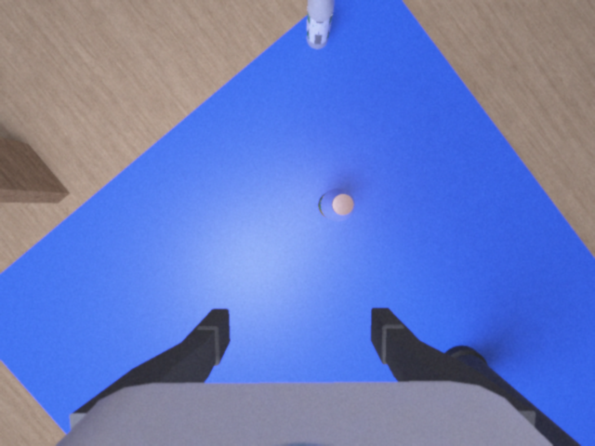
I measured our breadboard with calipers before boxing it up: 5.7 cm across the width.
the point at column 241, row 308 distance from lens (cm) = 54
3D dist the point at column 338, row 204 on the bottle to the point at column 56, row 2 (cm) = 199
